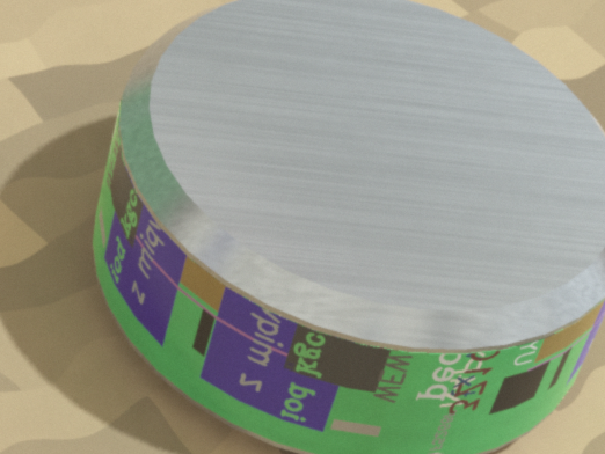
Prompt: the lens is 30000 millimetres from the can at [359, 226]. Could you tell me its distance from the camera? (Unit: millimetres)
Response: 30000 millimetres can't be right. It looks like about 315 millimetres.

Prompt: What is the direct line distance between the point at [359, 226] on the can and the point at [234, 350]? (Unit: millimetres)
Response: They're about 27 millimetres apart.

